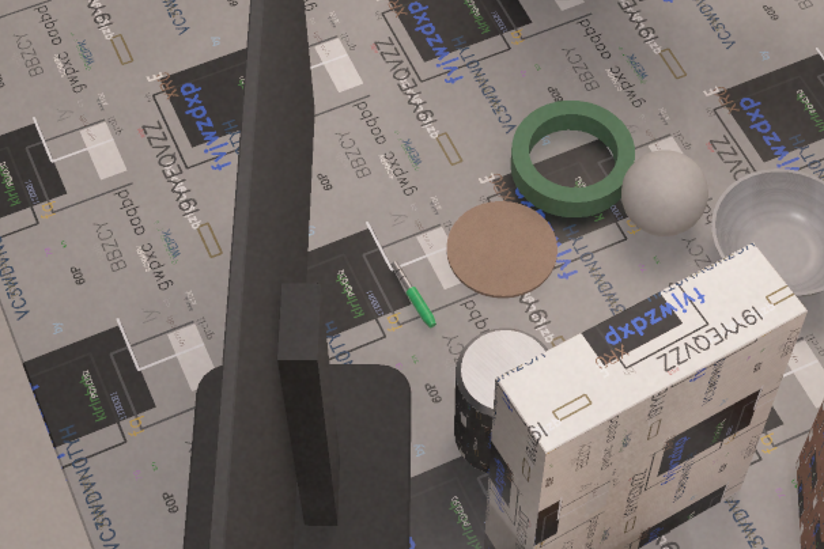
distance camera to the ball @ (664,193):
140.2 cm
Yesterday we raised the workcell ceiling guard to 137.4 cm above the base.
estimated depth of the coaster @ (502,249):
144.5 cm
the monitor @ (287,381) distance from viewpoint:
110.2 cm
